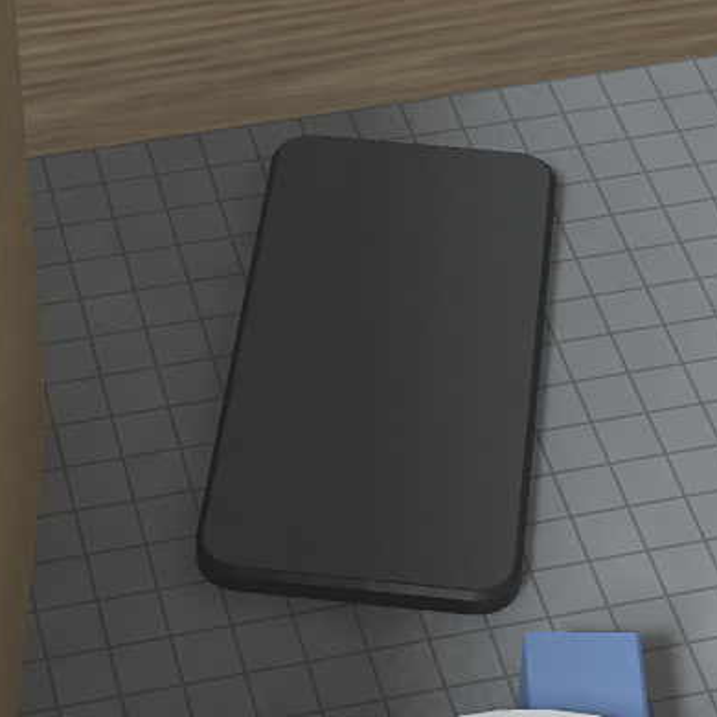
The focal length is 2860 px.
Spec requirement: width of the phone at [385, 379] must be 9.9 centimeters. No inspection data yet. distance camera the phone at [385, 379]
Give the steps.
Real size: about 7.4 cm
Edge pixels: (232, 360), (538, 387)
Apparent size = sqrt((538 - 232)^2 + (387 - 360)^2) = 307 px
Distance from the camera = focal length * real size / apparent size = 2860 * 7.4 / 307 = 68.9 cm
